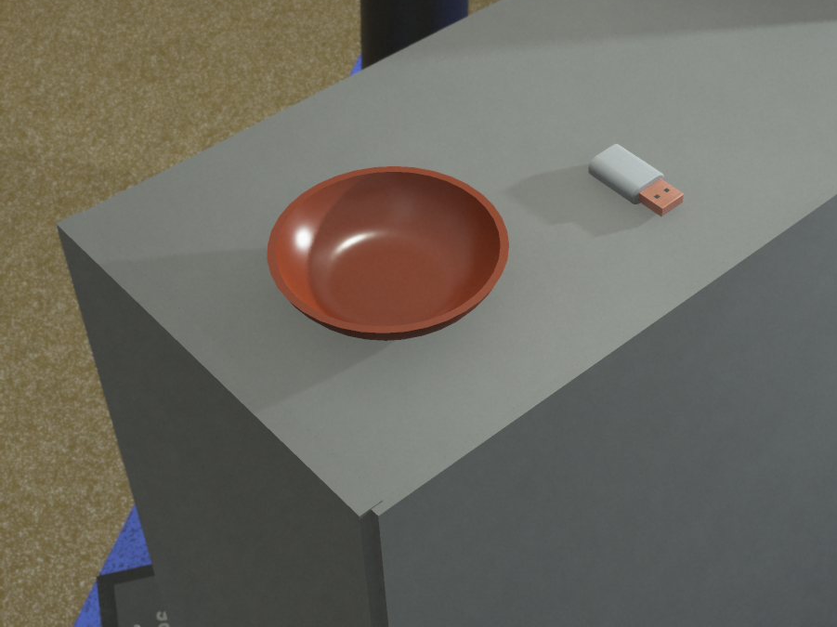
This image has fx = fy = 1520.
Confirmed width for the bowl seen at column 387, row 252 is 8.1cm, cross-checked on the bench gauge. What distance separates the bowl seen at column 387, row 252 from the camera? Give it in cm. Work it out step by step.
Physical span = 8.1 cm, as given
Endpoints: (268, 253), (507, 253)
Apparent span = 507 − 268 = 239 px
Depth = focal length × physical span / apparent span = 1520 × 8.1 / 239 = 51.5 cm
